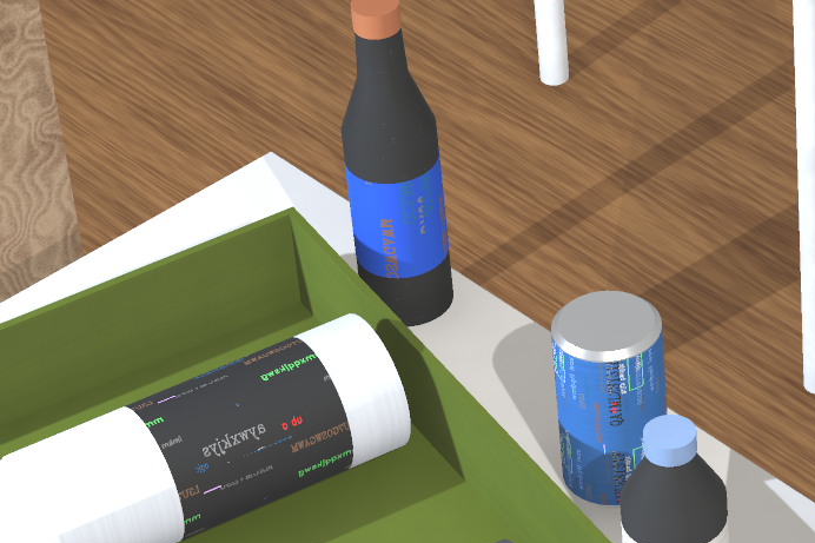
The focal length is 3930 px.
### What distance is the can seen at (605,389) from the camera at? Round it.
232 centimetres from the camera.

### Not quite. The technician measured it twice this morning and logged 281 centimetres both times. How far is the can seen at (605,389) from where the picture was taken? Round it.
281 centimetres, as you mentioned.

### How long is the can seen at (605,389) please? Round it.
16 centimetres.

